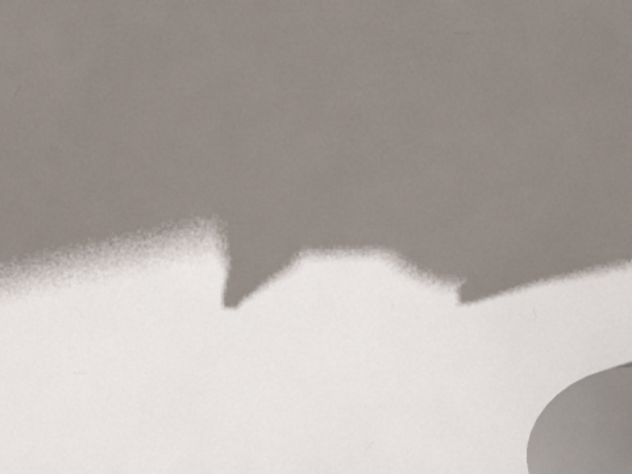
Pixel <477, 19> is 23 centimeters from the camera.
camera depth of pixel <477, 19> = 23 centimeters
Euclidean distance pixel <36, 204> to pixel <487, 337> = 20.4 centimeters
